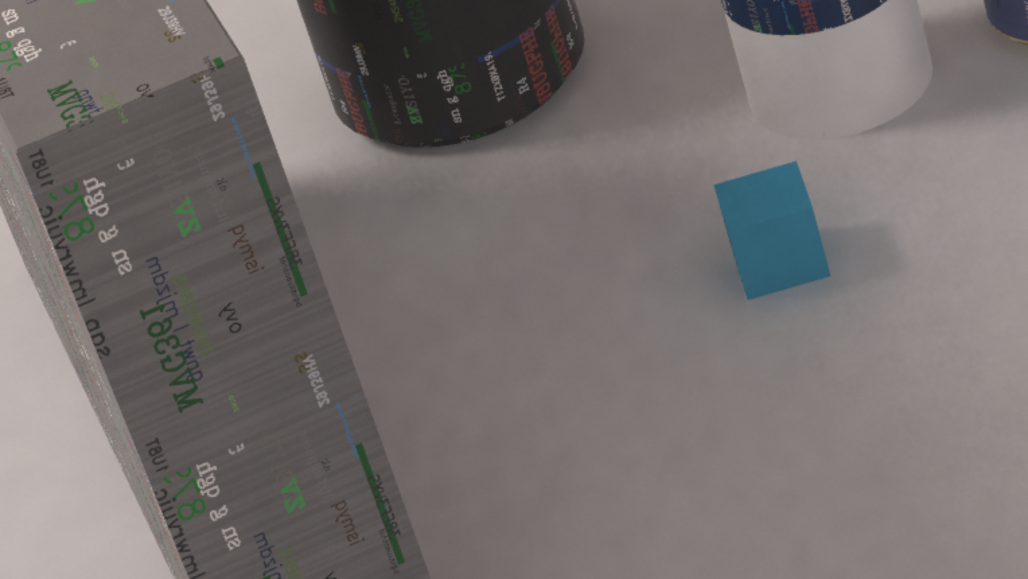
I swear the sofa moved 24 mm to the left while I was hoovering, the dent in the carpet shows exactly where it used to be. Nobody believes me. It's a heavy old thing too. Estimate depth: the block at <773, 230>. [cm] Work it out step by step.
True size ~ 2.6 cm
Edge pixels: (731, 242), (815, 218)
Size in pixels = sqrt((815 - 731)**2 + (242 - 218)**2) = 87 px
Focal length ~ 3690 px
Depth = focal length * true size / size in pixels = 3690 * 2.6 / 87 = 110.3 cm
